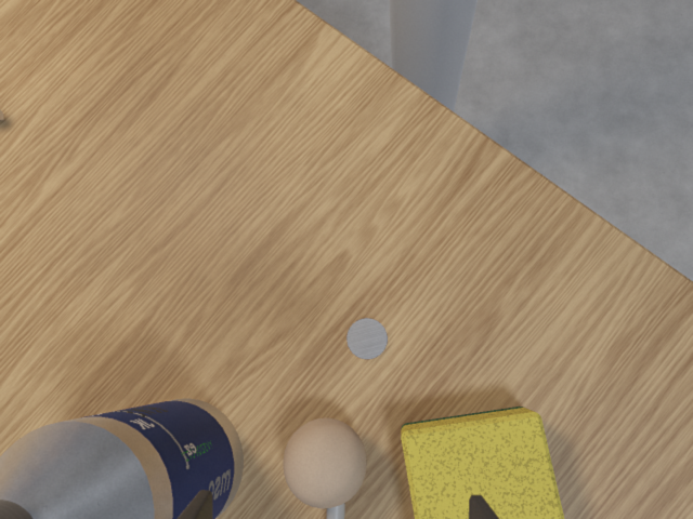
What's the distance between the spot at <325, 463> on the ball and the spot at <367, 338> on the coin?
~69 millimetres.
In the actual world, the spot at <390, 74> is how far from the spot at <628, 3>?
~1033 millimetres.
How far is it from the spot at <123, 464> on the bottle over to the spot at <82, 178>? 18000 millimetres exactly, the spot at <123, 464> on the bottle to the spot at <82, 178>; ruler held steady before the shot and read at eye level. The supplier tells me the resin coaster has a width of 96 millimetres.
That 18000 millimetres doesn't fit this picture. I'd estimate 199 millimetres.
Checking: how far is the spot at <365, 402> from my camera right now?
~257 millimetres.
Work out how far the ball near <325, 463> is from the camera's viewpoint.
~216 millimetres.
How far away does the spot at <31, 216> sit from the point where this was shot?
~299 millimetres.
